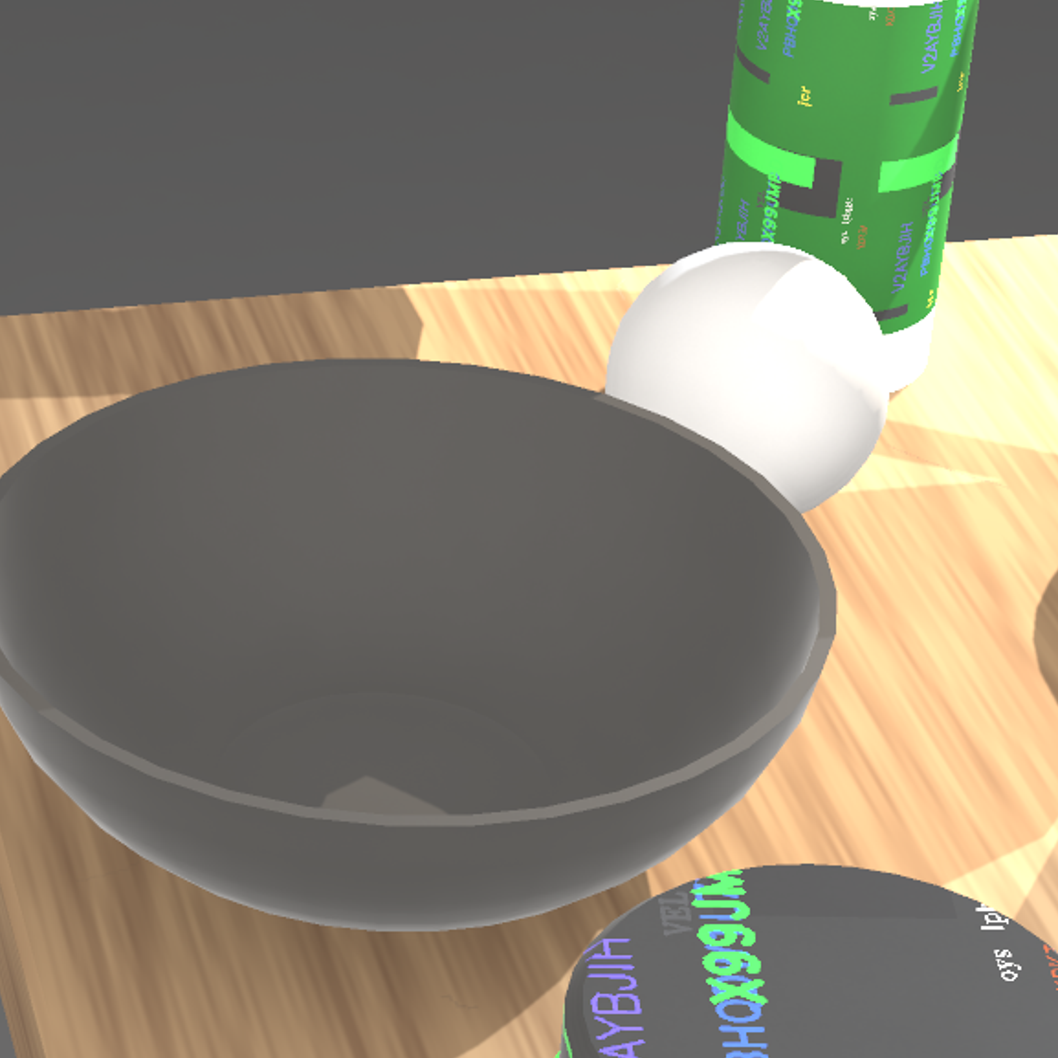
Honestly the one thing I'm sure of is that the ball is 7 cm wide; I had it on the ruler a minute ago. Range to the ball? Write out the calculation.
True size = 7.0 cm (your figure)
Edges: (646, 286), (880, 429)
Size in pixels = sqrt((880 - 646)^2 + (429 - 286)^2) = 274 px
Focal length ≈ 4010 px
Depth = focal length * true size / size in pixels = 4010 * 7.0 / 274 = 102.4 cm
